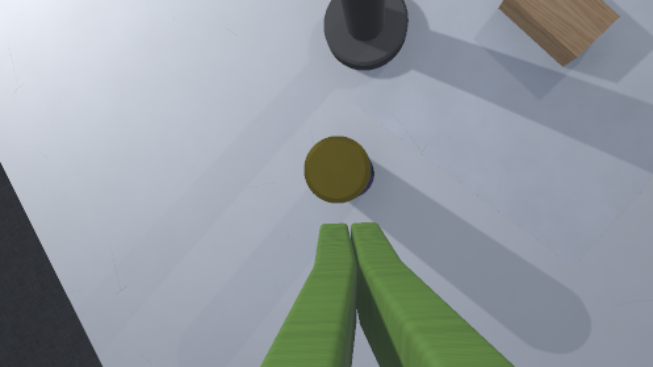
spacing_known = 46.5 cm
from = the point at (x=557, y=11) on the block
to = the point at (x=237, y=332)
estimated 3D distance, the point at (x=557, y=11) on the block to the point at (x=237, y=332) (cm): 46.5
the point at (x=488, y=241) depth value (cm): 37.7
